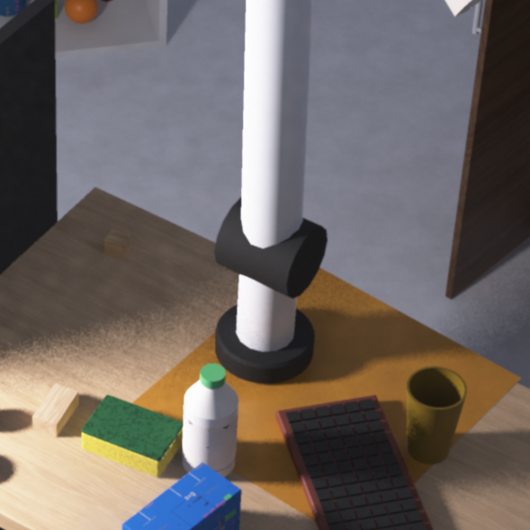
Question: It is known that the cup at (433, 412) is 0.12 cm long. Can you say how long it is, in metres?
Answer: I think there's been a mix-up: it looks like 0.12 metres, not 0.12 cm.

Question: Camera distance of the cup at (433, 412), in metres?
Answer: 2.93 metres

